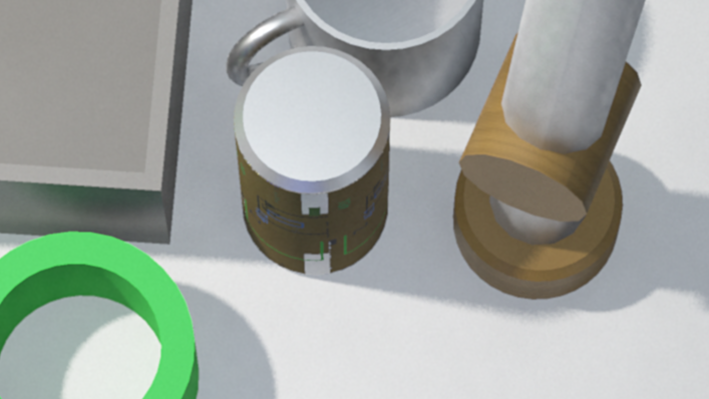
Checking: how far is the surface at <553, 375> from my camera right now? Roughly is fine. Approx. 1.5 meters.
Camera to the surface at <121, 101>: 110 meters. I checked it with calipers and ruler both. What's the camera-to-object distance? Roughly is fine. Roughly 1.6 meters. The 110 meters figure must have the wrong number or unit.
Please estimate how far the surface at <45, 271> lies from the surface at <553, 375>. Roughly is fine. Approx. 0.2 meters.
